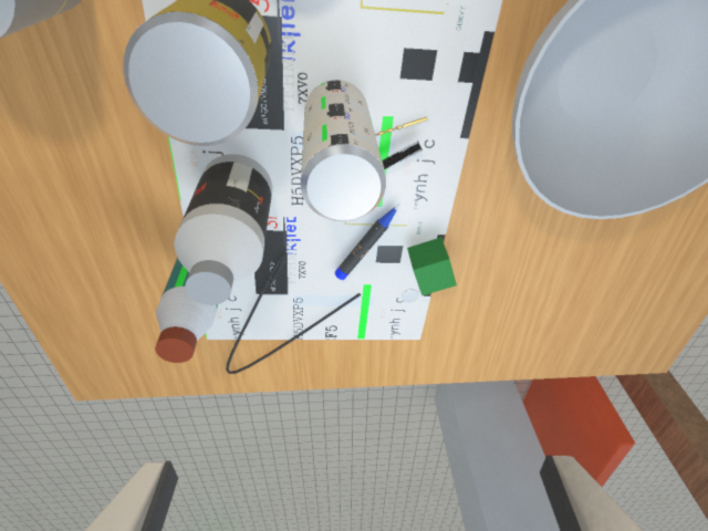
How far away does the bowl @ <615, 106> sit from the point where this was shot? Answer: The bowl @ <615, 106> sits about 39 cm away.
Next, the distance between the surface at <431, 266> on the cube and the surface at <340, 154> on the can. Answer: About 21 cm apart.
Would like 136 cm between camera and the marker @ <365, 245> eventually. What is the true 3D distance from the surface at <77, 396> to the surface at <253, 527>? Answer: 218 cm
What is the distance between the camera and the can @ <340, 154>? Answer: 26 cm from the camera.
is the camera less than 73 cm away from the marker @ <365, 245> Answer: Yes.
